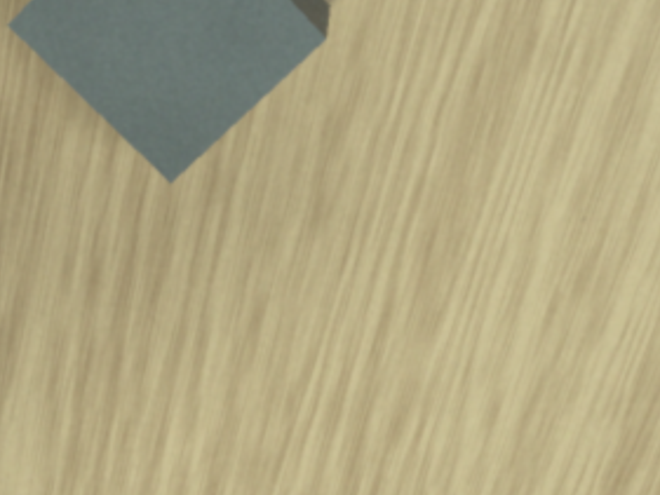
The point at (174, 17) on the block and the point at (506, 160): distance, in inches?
3

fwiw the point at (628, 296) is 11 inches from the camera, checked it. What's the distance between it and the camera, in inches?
11

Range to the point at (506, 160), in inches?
11

